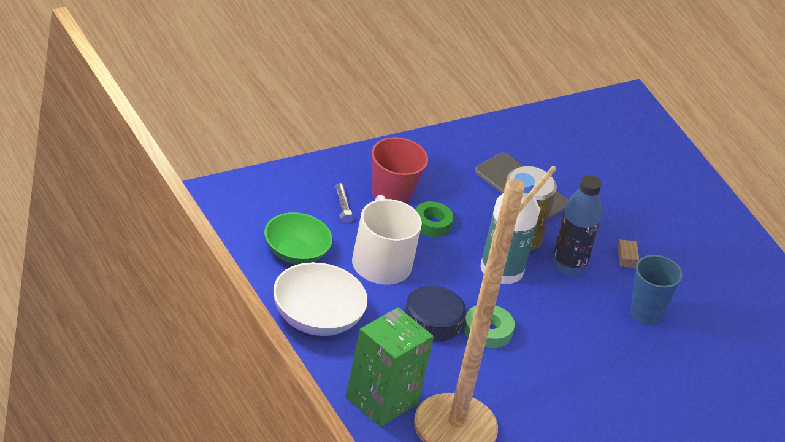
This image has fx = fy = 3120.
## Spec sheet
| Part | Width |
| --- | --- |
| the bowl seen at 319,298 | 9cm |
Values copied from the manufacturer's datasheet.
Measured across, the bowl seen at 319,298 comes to 9cm.
